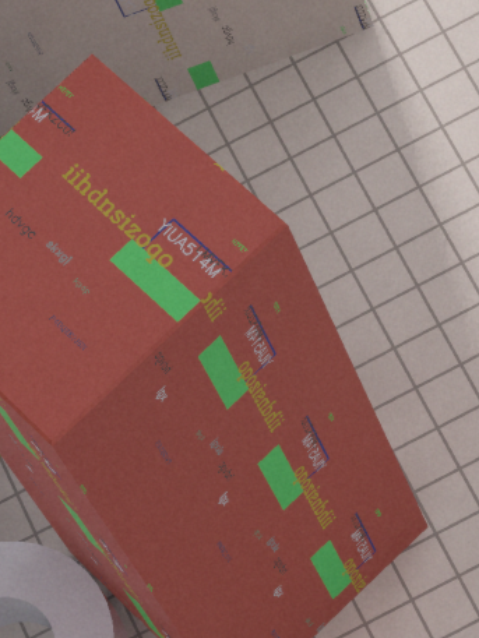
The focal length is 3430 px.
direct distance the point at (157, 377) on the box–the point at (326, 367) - 67 millimeters
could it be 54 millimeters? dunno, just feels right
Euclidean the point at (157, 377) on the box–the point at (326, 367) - 67 millimeters
